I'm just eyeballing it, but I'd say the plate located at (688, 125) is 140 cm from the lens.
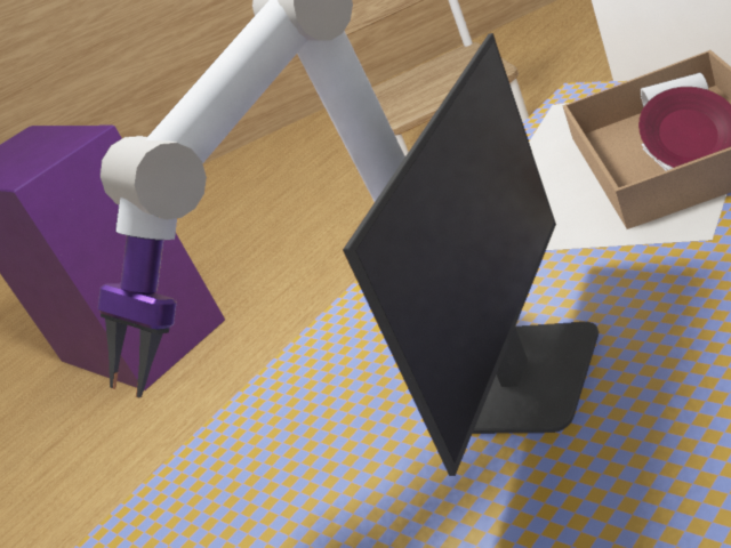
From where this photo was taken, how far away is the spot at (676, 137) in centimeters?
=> Approximately 161.4 cm.
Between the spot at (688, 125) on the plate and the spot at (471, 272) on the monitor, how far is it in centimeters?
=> Approximately 66.5 cm.
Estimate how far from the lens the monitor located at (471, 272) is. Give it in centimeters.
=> Approximately 118.1 cm.
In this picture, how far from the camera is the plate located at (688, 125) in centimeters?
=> Approximately 162.3 cm.
